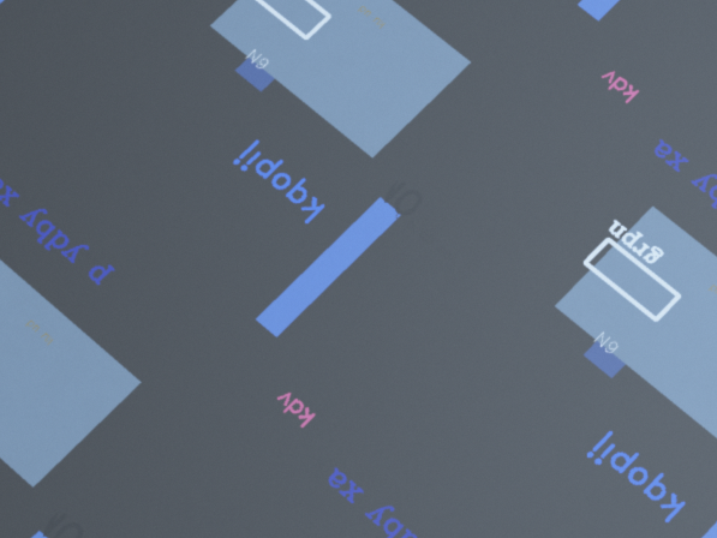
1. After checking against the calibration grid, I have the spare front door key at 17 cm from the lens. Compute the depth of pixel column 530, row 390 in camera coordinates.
33.9 cm
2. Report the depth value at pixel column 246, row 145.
35.5 cm
